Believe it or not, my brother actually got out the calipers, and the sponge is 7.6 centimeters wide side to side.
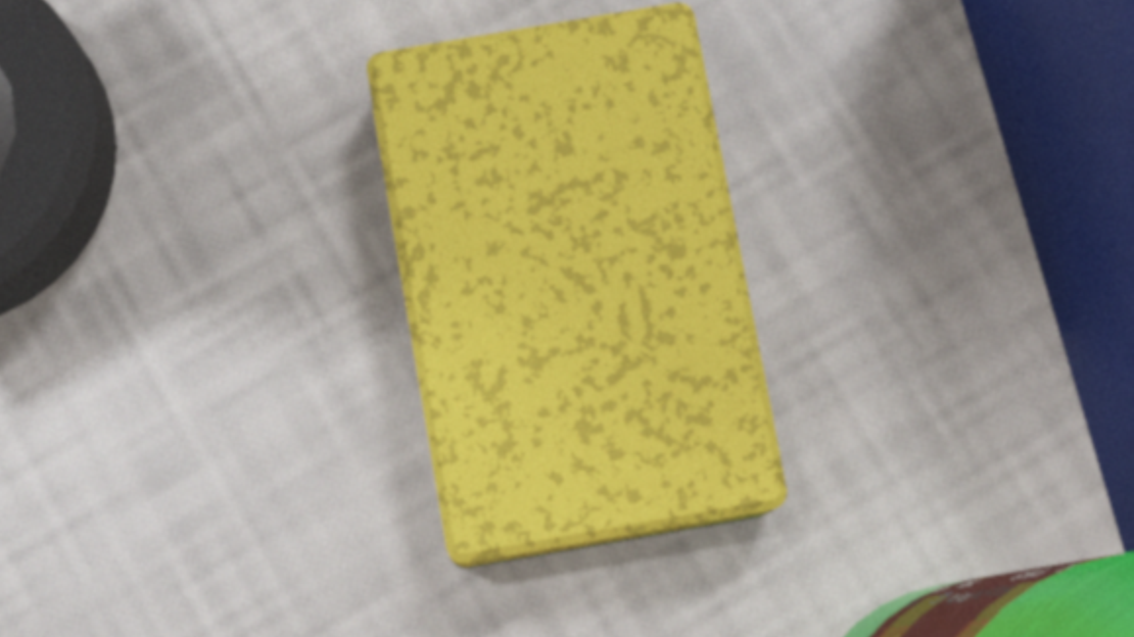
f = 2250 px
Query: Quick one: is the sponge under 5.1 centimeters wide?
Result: no
